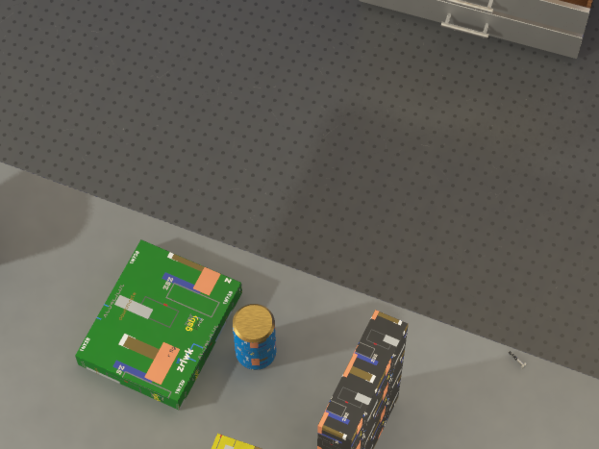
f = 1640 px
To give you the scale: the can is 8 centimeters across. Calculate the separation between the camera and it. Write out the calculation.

True span ≈ 8.0 cm, as given
Endpoints: (234, 336), (275, 336)
Span in pixels = 275 - 234 = 41 px
Depth = focal length * true span / span in pixels = 1640 * 8.0 / 41 = 320.0 cm
